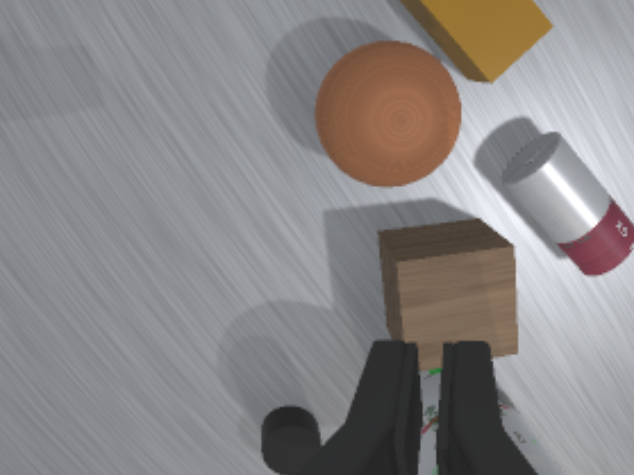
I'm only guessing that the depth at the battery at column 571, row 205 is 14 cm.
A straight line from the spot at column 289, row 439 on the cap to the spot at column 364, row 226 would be 10.3 cm long.
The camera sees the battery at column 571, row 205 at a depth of 26.7 cm.
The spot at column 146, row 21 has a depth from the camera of 26.9 cm.
